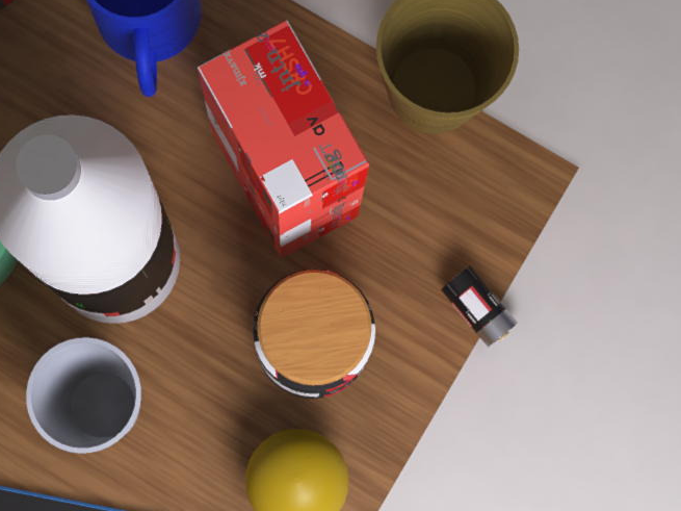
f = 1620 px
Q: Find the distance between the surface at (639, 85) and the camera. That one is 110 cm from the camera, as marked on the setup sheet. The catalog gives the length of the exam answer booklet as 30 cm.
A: 110 cm from the camera.
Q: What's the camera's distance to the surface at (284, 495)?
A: 98.8 cm.
